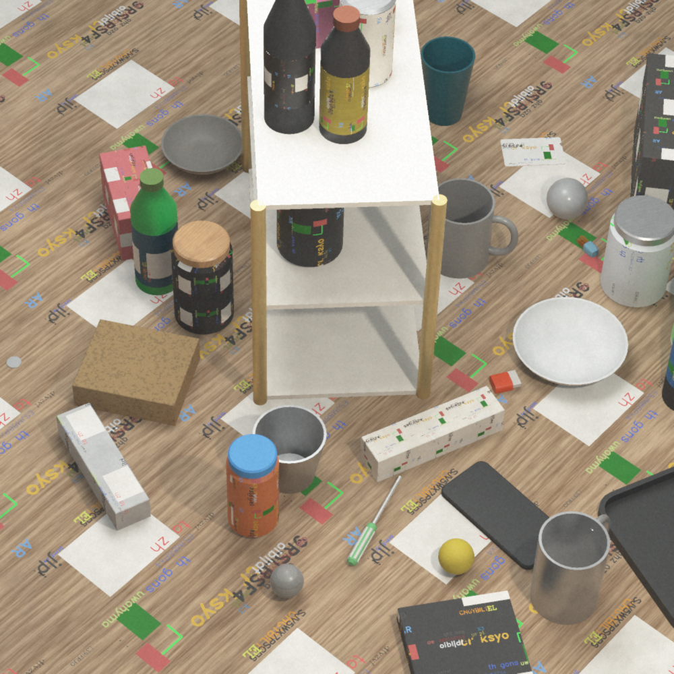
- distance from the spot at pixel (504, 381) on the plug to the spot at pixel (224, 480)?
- around 0.38 metres
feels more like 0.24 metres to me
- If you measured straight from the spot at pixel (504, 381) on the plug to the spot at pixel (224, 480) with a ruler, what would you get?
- around 0.38 metres
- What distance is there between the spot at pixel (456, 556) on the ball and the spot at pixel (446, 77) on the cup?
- around 0.76 metres
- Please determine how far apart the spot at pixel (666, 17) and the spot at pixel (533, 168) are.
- around 0.39 metres
